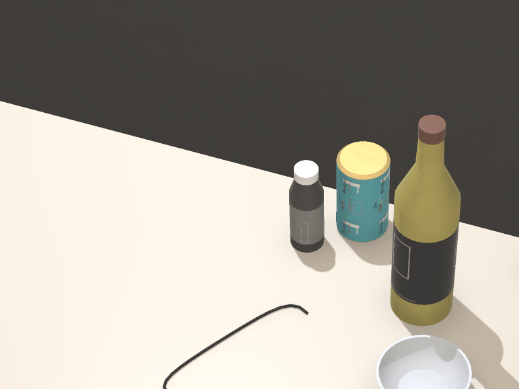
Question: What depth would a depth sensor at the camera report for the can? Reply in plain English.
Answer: The depth of the can is 2.01 m.

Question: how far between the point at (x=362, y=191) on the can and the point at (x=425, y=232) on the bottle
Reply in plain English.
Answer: Straight-line distance, the point at (x=362, y=191) on the can to the point at (x=425, y=232) on the bottle: 0.17 m.

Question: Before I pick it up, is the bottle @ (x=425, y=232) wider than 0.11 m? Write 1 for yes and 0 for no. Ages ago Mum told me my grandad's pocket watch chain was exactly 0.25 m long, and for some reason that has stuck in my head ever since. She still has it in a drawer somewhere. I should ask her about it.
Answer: 0.

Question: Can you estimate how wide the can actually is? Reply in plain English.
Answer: The true width of the can is 0.06 m.

